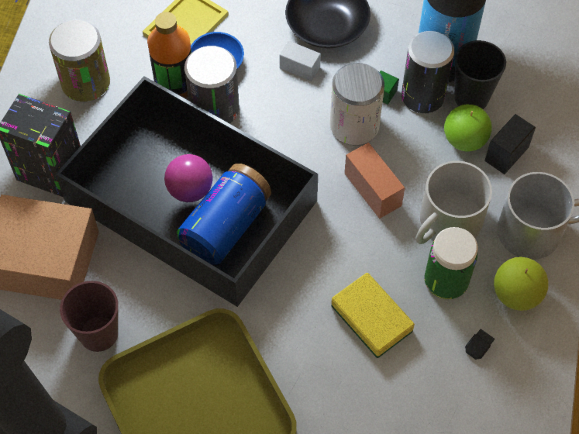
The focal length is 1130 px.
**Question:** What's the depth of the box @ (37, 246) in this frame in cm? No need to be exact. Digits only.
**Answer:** 151

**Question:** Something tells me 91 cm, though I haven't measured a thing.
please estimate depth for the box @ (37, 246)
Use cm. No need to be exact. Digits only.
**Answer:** 151

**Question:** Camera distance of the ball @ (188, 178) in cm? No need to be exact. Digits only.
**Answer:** 153

